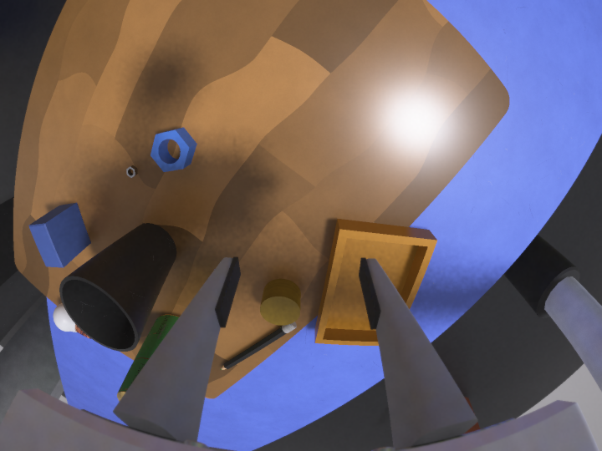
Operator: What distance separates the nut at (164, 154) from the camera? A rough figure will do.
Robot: It's roughly 0.21 m from the lens.
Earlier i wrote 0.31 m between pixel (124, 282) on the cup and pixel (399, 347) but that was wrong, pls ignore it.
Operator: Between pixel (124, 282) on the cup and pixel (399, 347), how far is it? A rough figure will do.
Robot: Roughly 0.18 m in a straight line.
